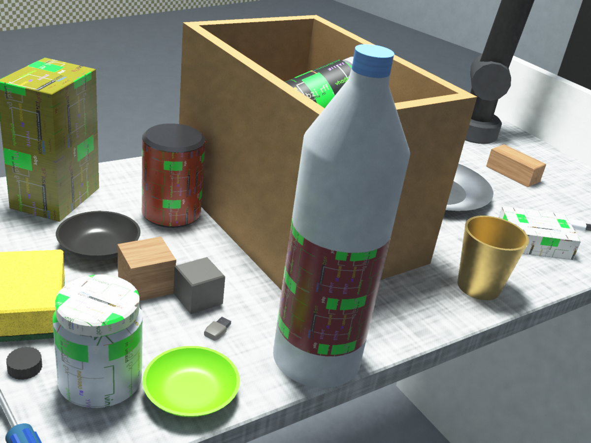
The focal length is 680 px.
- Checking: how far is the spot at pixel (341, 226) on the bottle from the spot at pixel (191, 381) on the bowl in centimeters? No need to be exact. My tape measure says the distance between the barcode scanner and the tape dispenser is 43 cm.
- 21 cm
